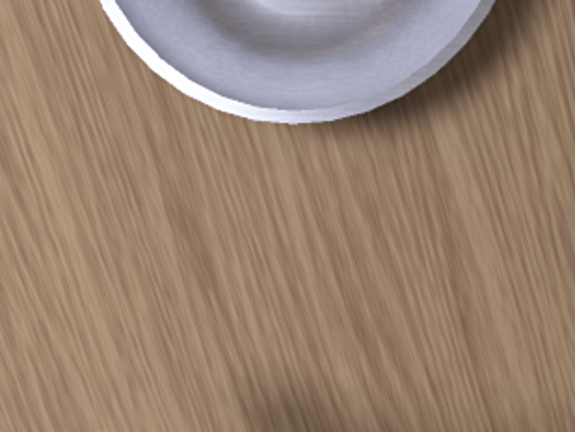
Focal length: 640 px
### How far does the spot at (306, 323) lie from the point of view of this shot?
192 millimeters.

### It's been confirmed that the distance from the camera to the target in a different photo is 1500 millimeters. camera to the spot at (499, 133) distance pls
186 millimeters.

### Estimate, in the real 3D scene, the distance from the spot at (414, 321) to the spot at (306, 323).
32 millimeters.

